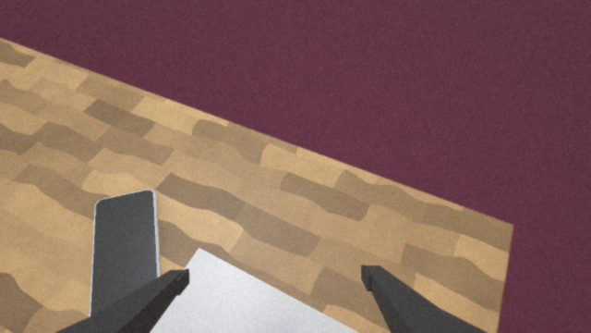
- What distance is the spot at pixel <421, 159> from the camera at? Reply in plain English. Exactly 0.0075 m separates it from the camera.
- It looks closer to 1.331 m, so I'd double-check that 0.0075 m.
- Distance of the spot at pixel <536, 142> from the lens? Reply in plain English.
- Roughly 1.367 m from the viewpoint.
